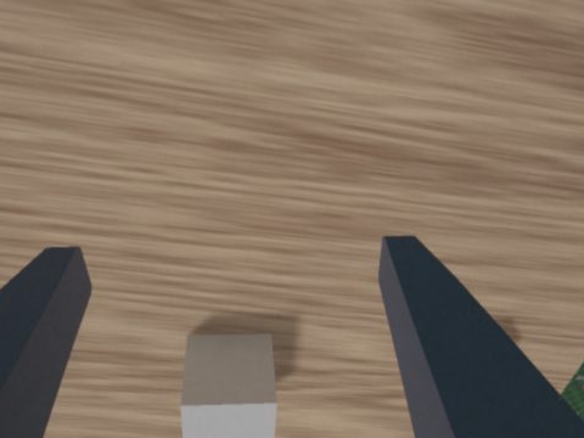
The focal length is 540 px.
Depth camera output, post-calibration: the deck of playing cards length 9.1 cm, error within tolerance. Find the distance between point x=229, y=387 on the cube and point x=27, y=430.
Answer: 20.4 cm
